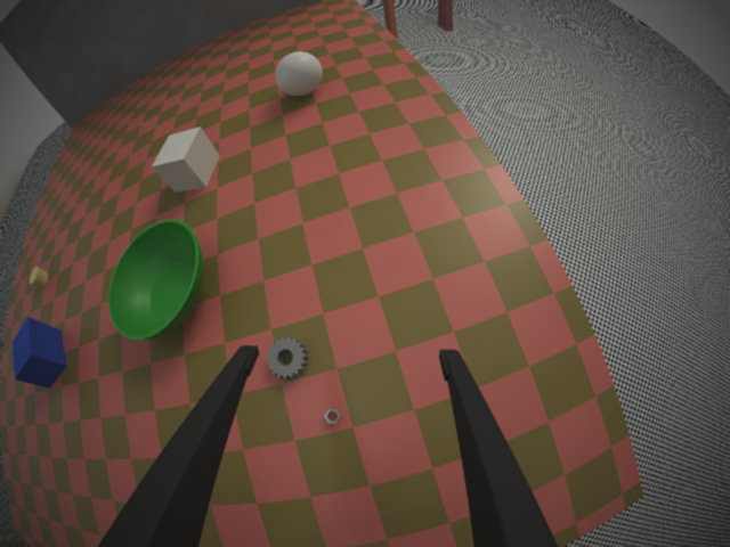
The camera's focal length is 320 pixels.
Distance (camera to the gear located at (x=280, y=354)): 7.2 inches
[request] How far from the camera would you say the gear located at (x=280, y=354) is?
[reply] 7.2 inches
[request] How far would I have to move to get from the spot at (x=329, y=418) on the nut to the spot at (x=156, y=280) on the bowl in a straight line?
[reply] 6.9 inches
